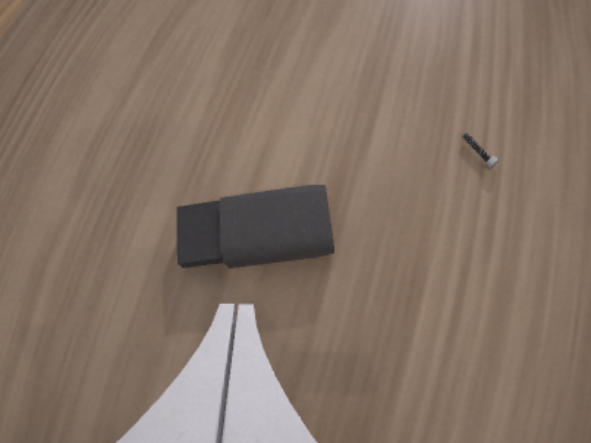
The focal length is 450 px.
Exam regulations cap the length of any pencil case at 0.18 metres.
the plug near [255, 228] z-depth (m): 0.15
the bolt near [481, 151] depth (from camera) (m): 0.17
